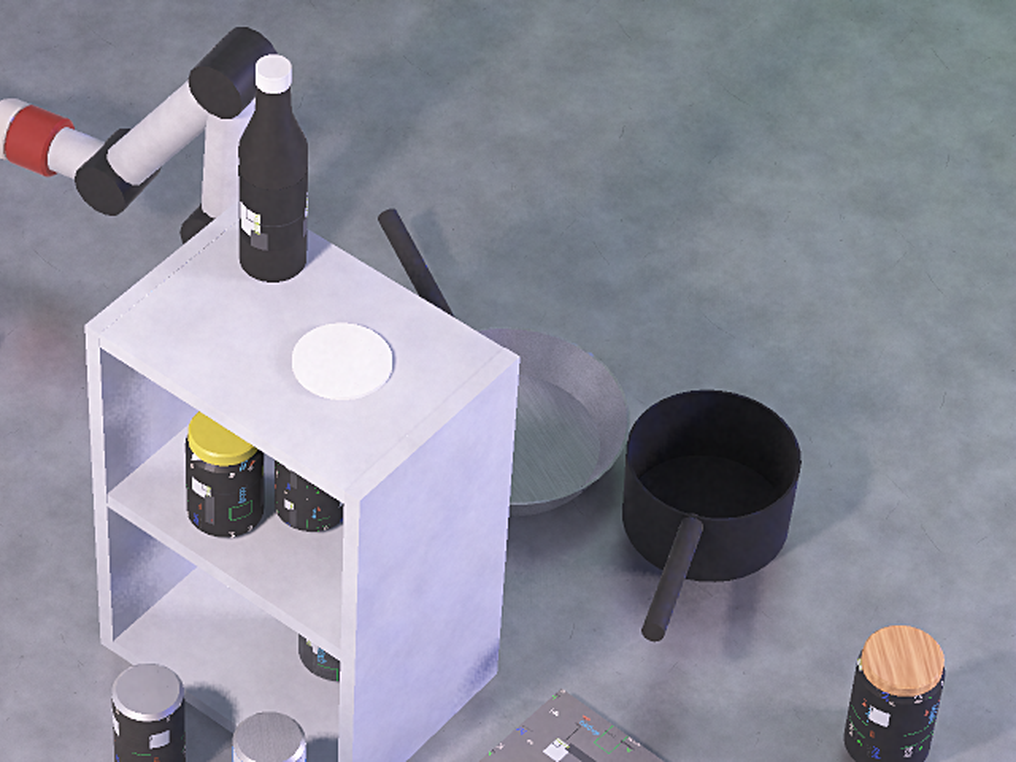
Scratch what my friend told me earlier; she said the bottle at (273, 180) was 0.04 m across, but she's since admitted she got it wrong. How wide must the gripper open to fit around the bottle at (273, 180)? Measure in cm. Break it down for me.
Distance: about 330.8 cm
Endpoints: (238, 168), (307, 168)
Apparent span = 307 - 238 = 69 px
Focal length: about 3840 px
Real span = distance * apparent span / focal length = 330.8 * 69 / 3840 = 5.9 cm
